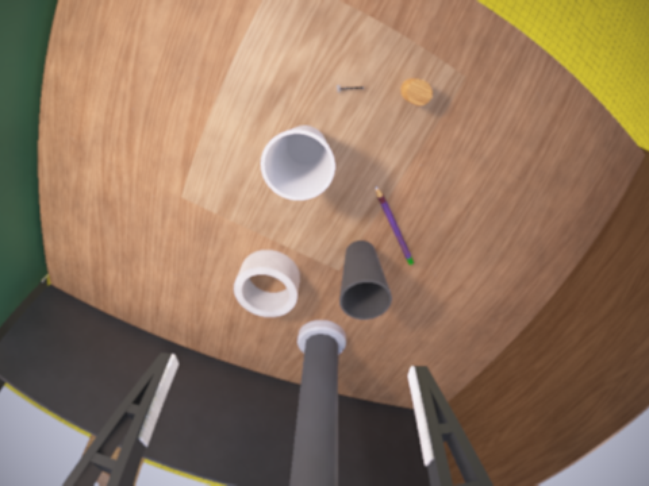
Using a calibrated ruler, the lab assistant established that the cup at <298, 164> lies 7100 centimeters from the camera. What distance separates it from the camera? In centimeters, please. That 7100 centimeters doesn't fit this picture. I'd estimate 42.9 centimeters.
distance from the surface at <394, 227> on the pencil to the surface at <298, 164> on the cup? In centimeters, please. Approx. 16.6 centimeters.
